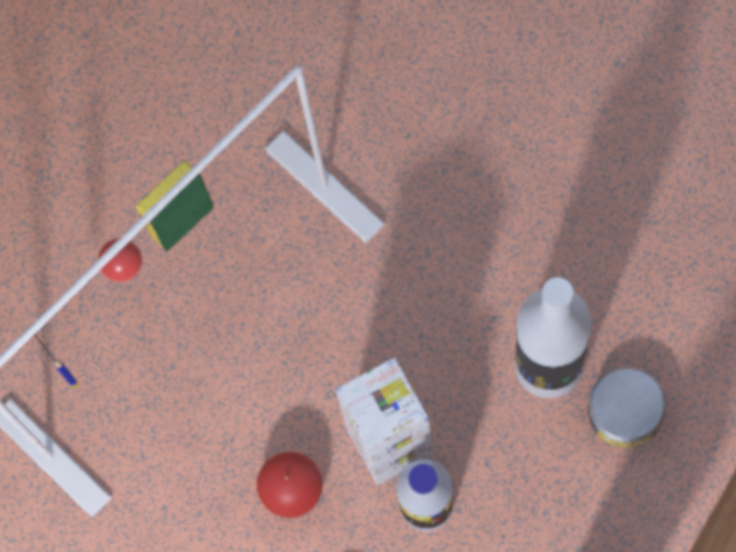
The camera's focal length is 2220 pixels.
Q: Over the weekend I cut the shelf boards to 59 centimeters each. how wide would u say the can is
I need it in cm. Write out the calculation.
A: Depth ~ 241.7 cm
Opposite edges: (592, 389), (661, 424)
Apparent size = sqrt((661 - 592)**2 + (424 - 389)**2) = 77 px
Actual size = depth * apparent size / focal length = 241.7 * 77 / 2220 = 8.4 cm
